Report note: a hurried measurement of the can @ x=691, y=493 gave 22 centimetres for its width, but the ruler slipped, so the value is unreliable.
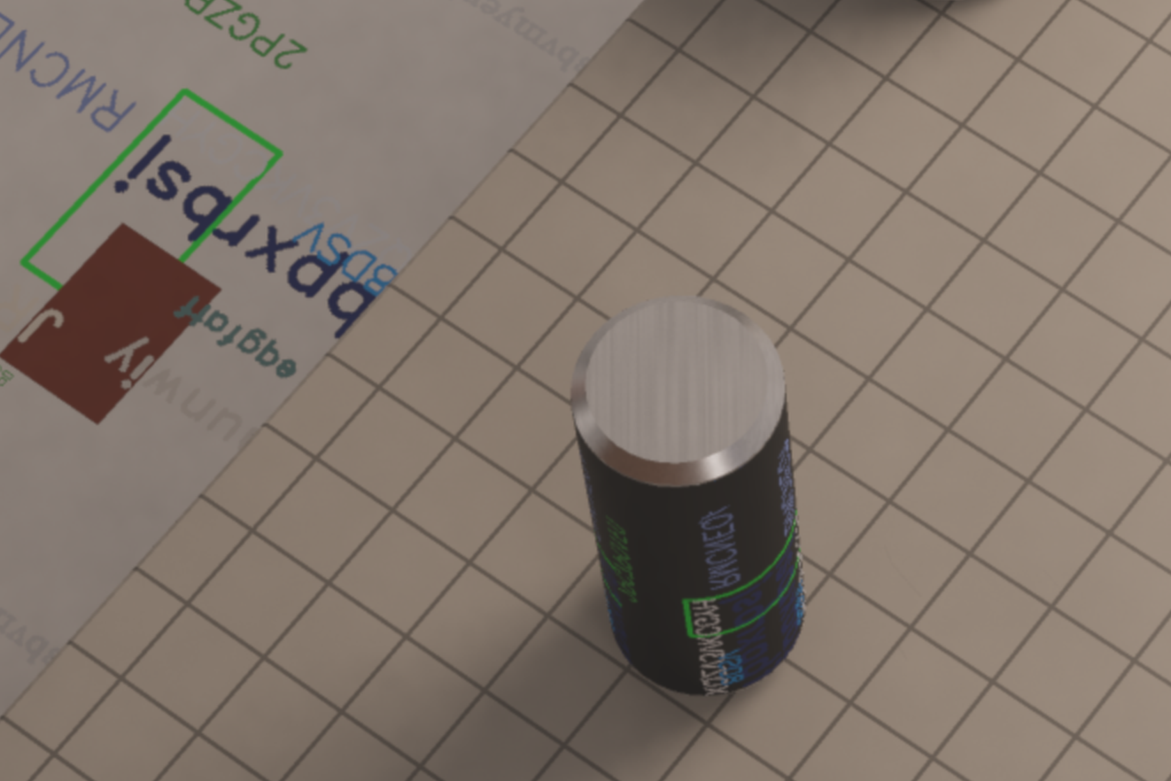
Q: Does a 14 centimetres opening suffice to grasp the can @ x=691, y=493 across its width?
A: yes
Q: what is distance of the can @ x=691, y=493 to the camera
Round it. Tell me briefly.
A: Somewhere near 113 centimetres.
